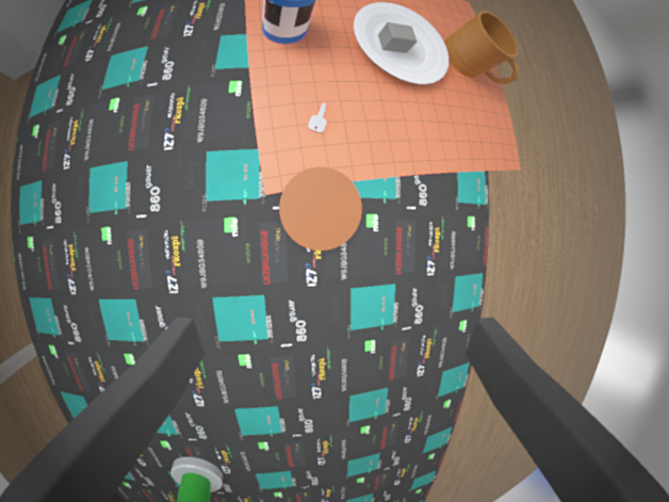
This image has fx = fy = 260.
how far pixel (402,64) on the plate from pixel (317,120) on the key 15.9cm
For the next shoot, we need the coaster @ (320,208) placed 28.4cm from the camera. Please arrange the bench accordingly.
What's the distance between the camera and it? 29.1cm
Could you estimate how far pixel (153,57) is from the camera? 21.2cm
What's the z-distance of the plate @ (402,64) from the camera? 29.3cm
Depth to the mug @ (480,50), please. 25.5cm
